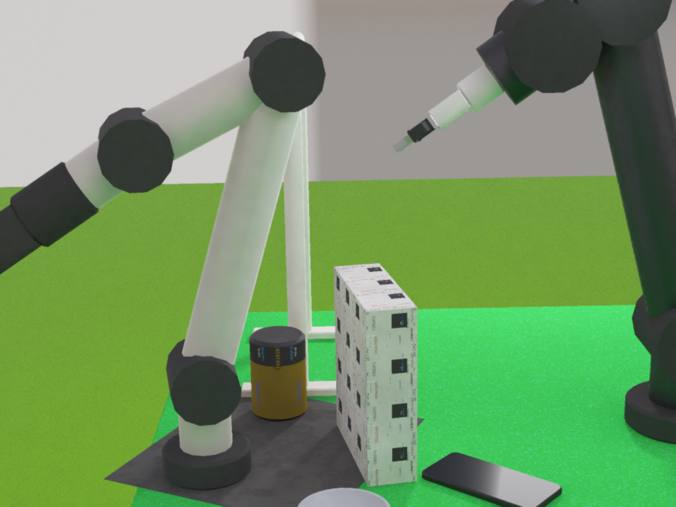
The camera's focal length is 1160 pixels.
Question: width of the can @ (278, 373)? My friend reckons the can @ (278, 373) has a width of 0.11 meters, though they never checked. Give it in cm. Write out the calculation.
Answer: Distance ≈ 152.4 cm
Edge pixels: (251, 374), (306, 372)
Size in the image = √((306 - 251)² + (374 - 372)²) = 55 px
True size = distance · size in the image / focal length = 152.4 · 55 / 1160 = 7.2 cm
